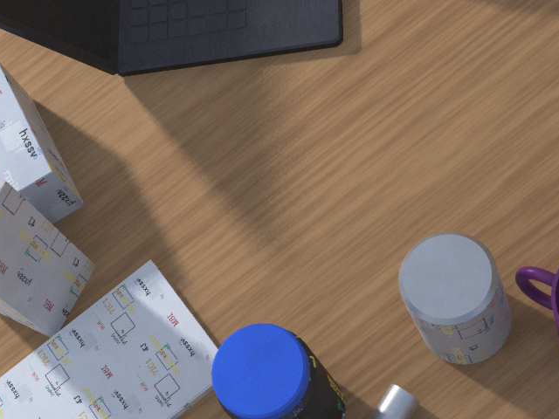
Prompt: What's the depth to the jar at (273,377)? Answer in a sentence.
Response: Its depth is about 101.2 cm.

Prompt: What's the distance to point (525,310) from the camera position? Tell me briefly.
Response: Looks like 112 cm.

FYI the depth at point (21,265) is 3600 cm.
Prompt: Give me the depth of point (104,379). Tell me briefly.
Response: Around 117.8 cm.

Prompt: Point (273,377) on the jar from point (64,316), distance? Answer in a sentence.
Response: They're about 27.4 cm apart.

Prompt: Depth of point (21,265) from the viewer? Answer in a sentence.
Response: Roughly 112.5 cm. The 3600 cm figure must have the wrong number or unit.

